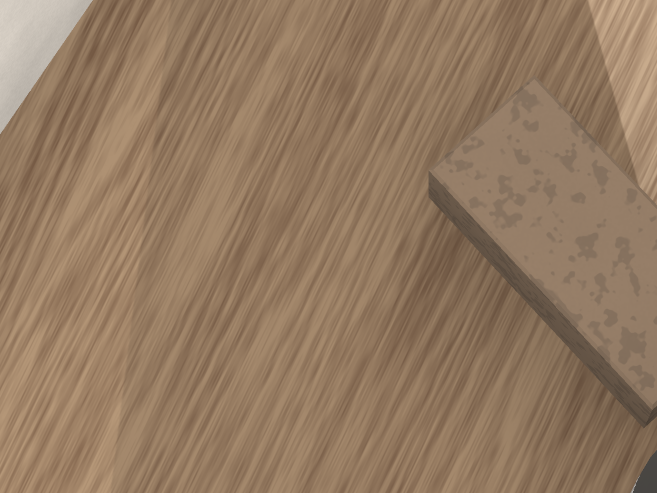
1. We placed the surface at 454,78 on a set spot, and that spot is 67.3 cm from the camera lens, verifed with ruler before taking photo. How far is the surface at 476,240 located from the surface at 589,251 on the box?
~2.7 cm
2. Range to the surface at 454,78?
67.3 cm
